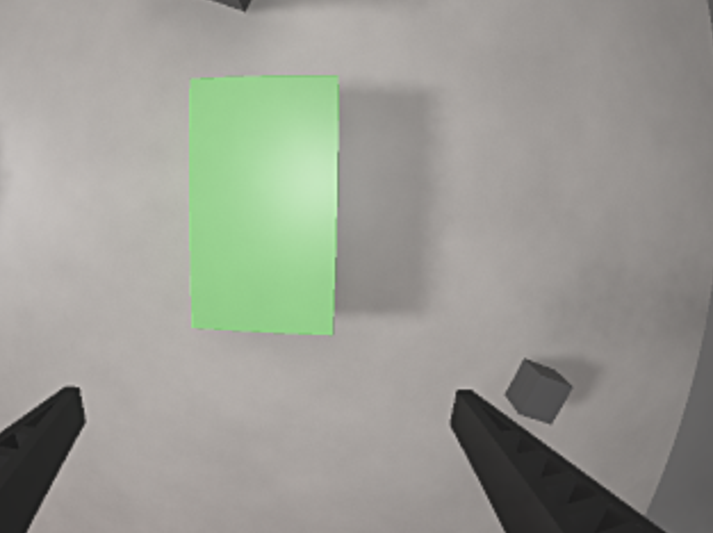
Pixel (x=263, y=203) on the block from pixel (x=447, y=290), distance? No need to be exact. 10 cm
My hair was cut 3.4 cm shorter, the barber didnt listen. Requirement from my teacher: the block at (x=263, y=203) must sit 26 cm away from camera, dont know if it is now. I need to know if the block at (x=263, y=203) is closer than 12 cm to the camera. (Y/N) N
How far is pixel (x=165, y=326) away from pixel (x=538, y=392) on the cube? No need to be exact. 19 cm
